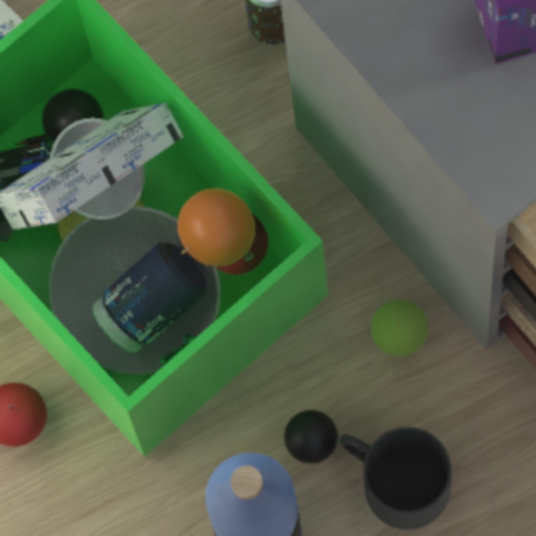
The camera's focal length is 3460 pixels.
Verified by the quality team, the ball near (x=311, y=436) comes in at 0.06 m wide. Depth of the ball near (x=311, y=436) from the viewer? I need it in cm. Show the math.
True size ≈ 6.0 cm (your figure)
Endpoints: (284, 437), (337, 437)
Apparent size = 337 − 284 = 53 px
Distance = focal length × true size ÷ apparent size = 3460 × 6.0 ÷ 53 = 391.7 cm
